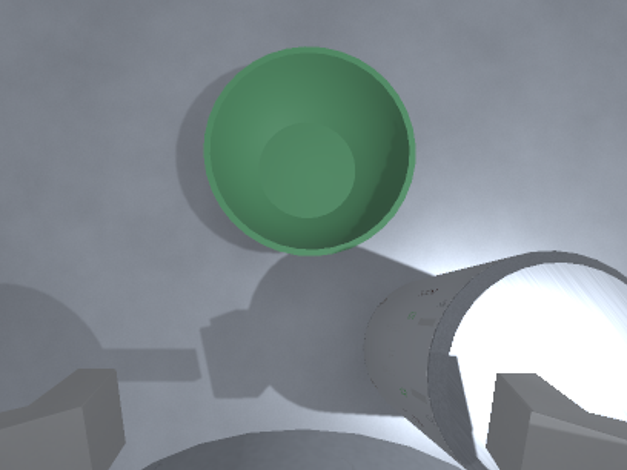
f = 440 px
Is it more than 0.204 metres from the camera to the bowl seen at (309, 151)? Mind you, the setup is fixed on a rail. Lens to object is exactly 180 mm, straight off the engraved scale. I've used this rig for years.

no

